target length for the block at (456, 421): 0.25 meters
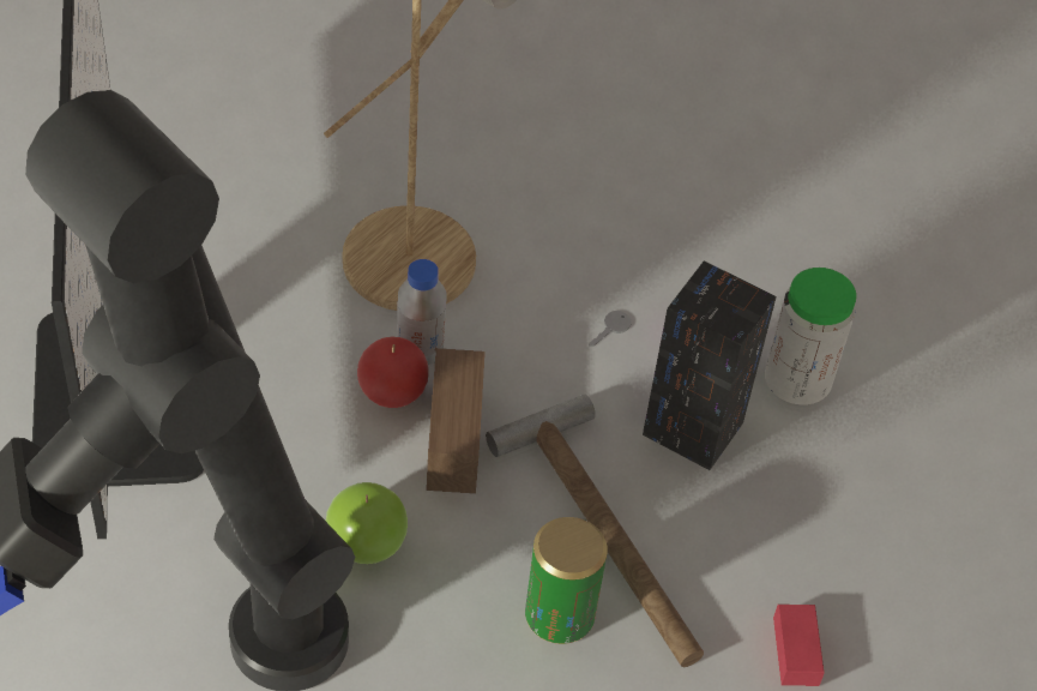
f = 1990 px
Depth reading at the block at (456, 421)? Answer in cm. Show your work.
Physical span ~ 14.0 cm
Edge pixels: (451, 490), (460, 350)
Span in the image = sqrt((460 - 451)**2 + (490 - 350)**2) = 140 px
Depth = focal length * physical span / span in the image = 1990 * 14.0 / 140 = 199.0 cm
